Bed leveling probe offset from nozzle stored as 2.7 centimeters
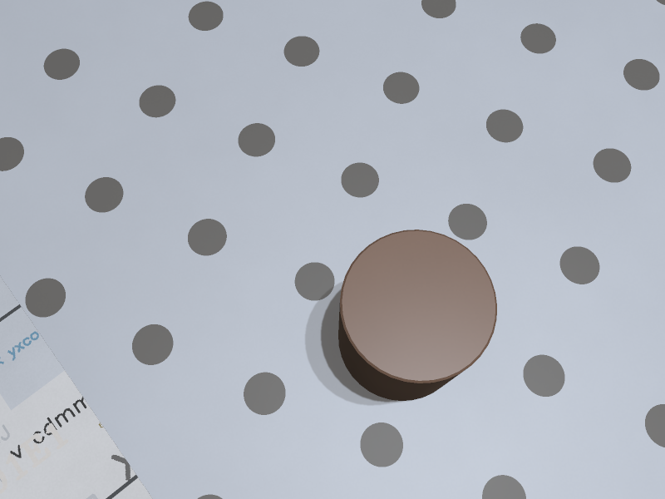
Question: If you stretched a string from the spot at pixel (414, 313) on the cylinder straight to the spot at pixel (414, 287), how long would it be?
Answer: around 0.8 centimeters

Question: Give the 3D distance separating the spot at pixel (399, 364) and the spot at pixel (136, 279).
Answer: around 12 centimeters

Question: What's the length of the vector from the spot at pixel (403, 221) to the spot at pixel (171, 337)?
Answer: around 10.2 centimeters

